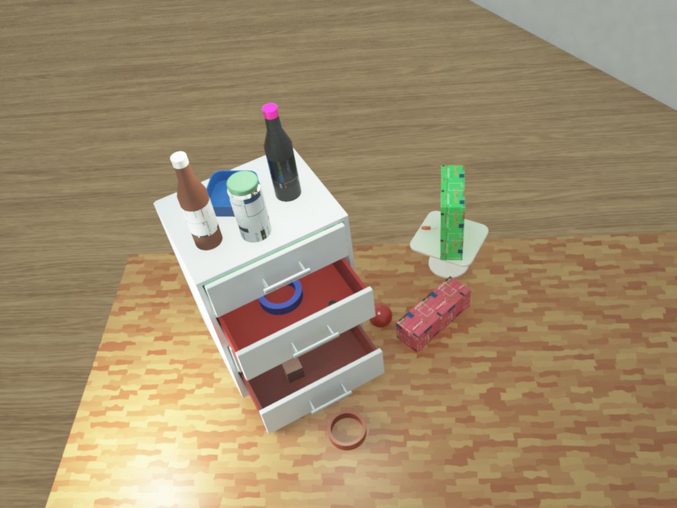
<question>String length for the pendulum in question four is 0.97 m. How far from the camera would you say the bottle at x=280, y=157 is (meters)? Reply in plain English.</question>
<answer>Maybe 1.39 m.</answer>
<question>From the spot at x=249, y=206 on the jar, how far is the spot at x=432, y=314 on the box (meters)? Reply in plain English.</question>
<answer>Roughly 0.62 m.</answer>
